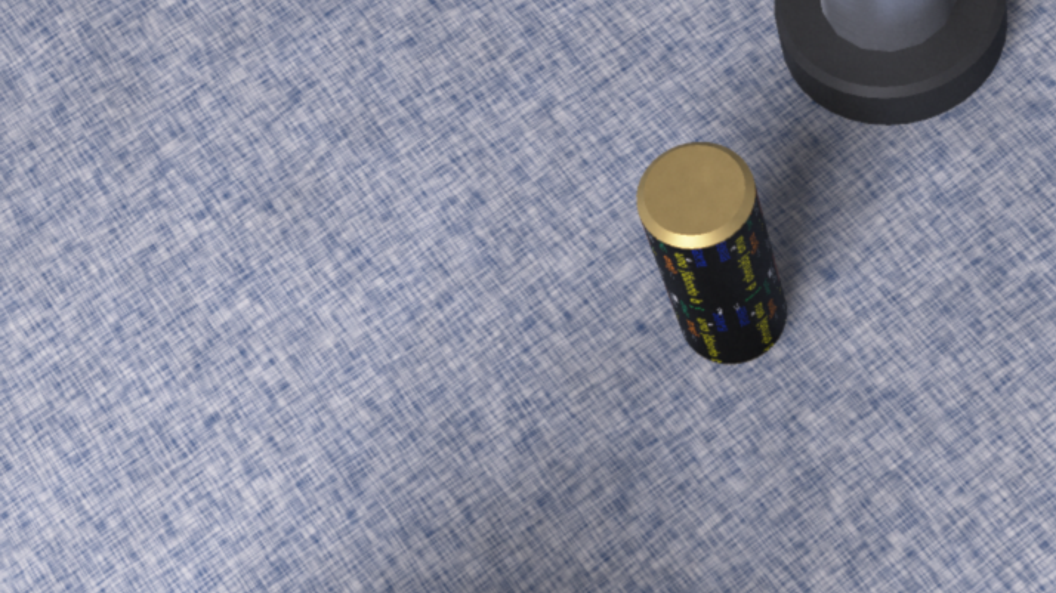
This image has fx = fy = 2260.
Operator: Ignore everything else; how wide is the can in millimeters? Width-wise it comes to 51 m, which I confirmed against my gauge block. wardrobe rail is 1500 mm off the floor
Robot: That 51 m doesn't fit this picture. I'd estimate 51 mm.
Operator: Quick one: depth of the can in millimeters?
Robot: Approx. 986 mm
